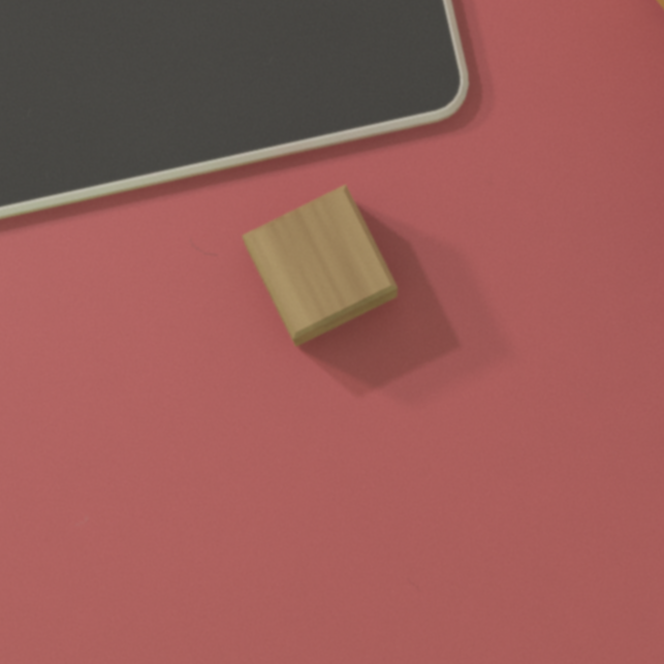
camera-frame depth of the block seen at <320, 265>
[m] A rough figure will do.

0.89

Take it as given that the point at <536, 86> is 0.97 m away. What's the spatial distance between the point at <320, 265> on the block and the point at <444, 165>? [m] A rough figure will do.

0.06

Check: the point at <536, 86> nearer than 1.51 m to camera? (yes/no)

yes

